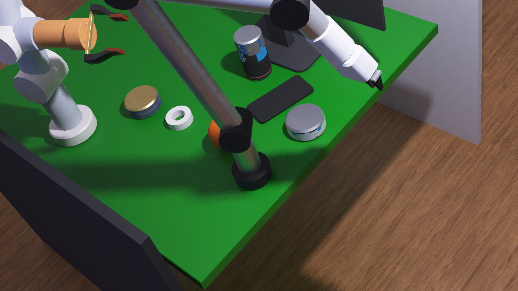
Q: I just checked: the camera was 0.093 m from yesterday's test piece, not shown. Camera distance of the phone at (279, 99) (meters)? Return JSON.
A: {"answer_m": 1.57}
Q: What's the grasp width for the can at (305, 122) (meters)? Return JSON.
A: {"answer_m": 0.08}
